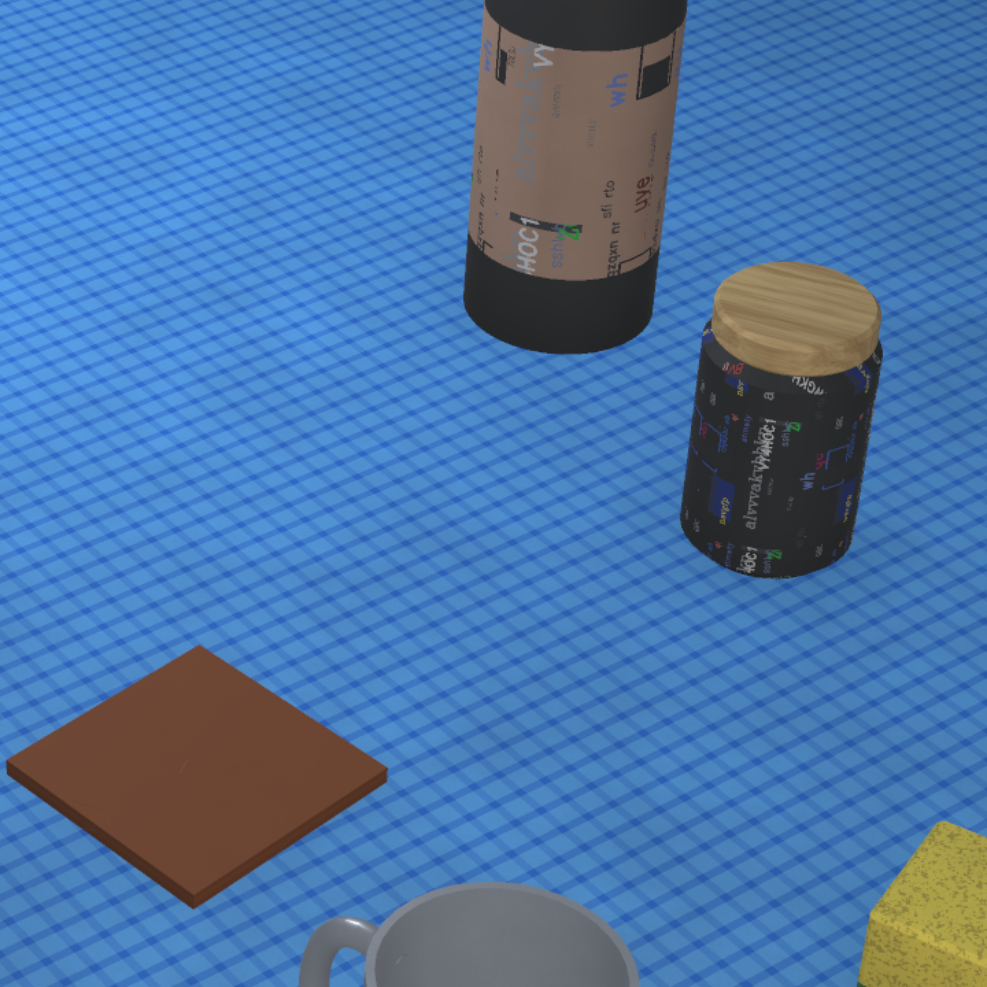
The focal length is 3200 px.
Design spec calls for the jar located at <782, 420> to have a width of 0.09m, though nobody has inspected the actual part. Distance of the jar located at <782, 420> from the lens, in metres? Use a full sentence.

The camera is separated from the jar located at <782, 420> by 1.27m.

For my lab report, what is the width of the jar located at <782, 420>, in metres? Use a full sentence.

In reality, the jar located at <782, 420> is 0.07m wide.

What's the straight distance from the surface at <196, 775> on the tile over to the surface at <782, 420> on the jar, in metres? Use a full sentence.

Measured in 3D, the distance from the surface at <196, 775> on the tile to the surface at <782, 420> on the jar is 0.28m.

